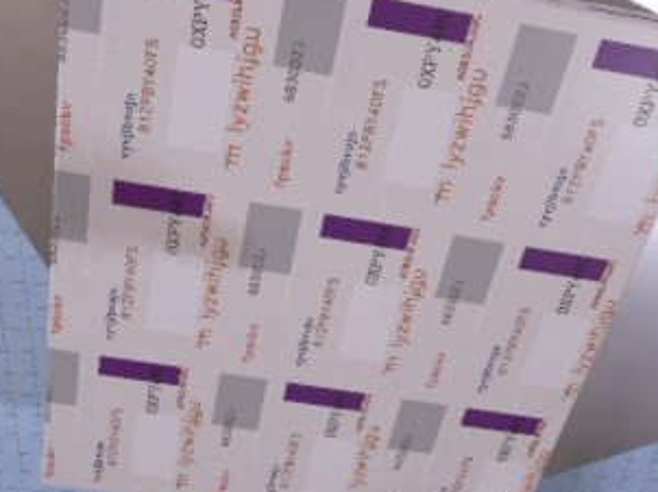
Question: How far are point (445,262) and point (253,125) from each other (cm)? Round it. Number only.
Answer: 6

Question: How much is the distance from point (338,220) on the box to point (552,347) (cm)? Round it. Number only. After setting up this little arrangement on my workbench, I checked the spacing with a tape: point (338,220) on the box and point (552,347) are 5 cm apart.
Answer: 5

